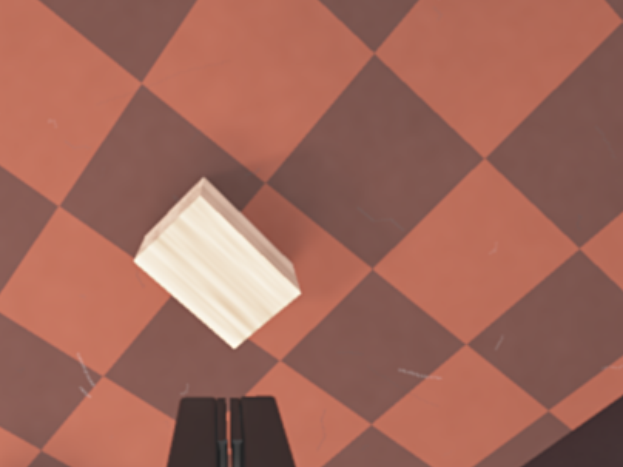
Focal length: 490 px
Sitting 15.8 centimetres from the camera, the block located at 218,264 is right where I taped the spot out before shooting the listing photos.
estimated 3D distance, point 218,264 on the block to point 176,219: 2 centimetres
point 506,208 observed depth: 19.5 centimetres
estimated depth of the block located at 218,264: 15.8 centimetres
